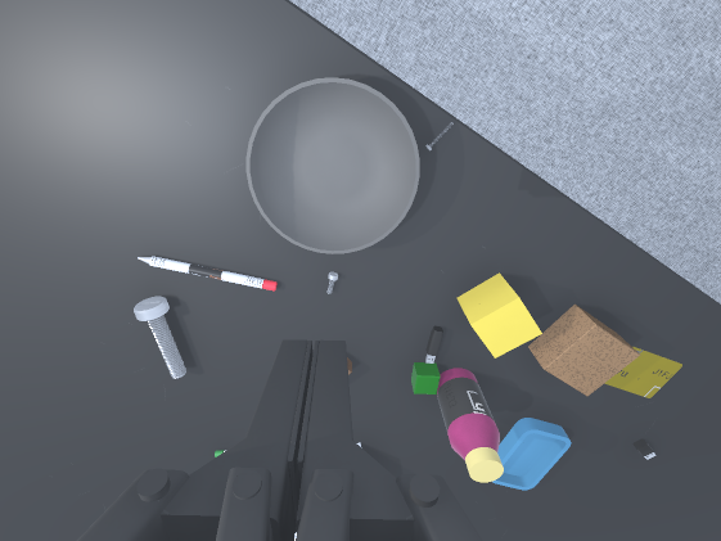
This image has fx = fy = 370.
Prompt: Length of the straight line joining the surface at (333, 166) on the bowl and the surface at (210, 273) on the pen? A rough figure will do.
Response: Approx. 16 cm

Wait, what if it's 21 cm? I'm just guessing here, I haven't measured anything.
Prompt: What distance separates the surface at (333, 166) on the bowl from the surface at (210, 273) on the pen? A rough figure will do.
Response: Approx. 16 cm

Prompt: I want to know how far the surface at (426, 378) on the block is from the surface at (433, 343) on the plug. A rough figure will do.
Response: Approx. 4 cm

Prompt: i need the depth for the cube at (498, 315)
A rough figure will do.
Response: Approx. 33 cm

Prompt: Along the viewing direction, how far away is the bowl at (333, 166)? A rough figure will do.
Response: Approx. 31 cm

